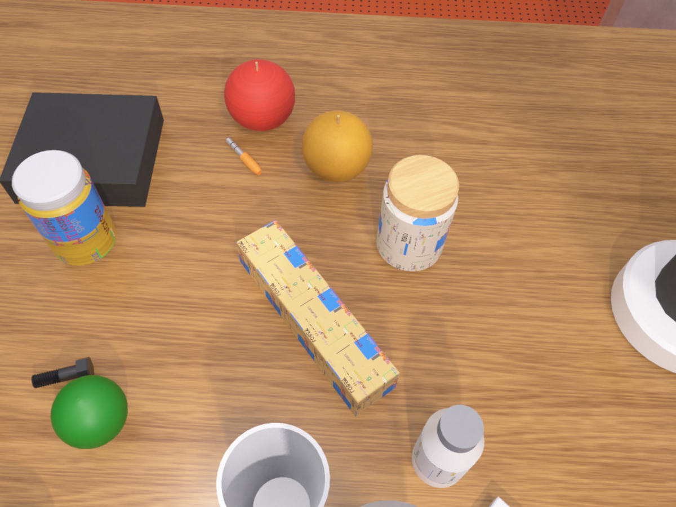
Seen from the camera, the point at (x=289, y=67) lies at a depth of 73.9 cm.
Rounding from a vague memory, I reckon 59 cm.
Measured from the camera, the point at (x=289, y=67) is 73.9 cm away.
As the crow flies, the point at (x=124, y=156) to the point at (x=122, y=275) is 12.1 cm.
